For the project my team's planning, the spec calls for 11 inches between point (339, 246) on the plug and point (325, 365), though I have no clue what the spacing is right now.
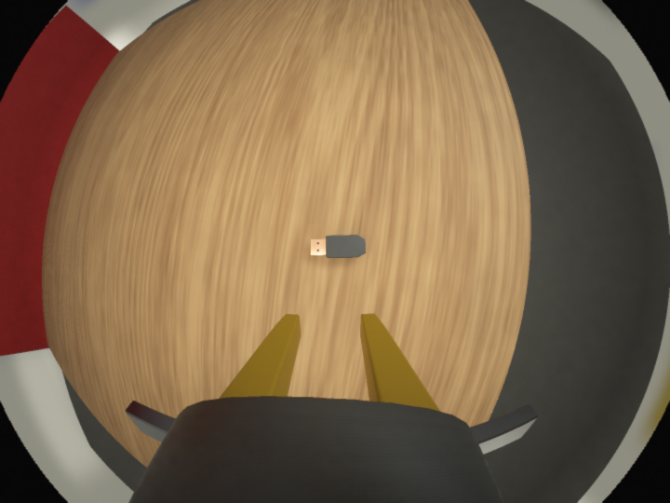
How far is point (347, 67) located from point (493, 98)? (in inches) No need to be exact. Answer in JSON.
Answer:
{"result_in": 6}
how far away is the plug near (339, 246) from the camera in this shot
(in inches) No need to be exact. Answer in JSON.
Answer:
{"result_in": 7}
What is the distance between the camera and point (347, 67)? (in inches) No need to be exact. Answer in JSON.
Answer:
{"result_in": 7}
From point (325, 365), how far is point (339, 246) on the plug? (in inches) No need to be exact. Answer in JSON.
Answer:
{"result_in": 4}
